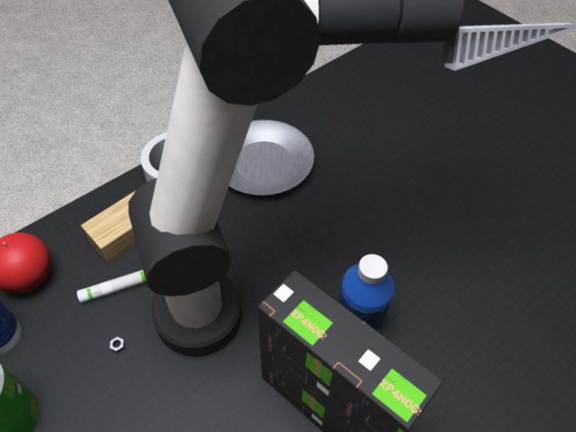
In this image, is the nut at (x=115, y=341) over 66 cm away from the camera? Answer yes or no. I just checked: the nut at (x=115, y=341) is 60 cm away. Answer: No.
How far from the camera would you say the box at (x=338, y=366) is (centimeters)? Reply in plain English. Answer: Relative to the camera, the box at (x=338, y=366) sits at a depth of 42 cm.
